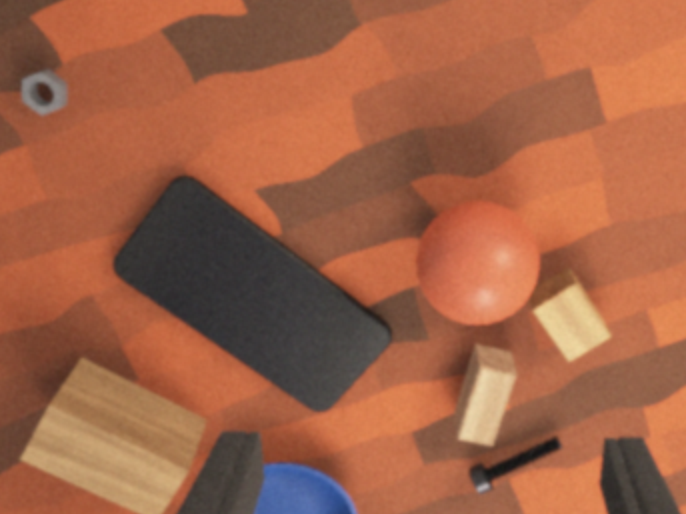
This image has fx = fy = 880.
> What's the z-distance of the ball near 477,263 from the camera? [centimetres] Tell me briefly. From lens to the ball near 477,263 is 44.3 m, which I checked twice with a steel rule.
About 44.3 centimetres, going by the photo. Is 44.3 m a typo?
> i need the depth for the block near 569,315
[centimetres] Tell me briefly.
49.2 centimetres.
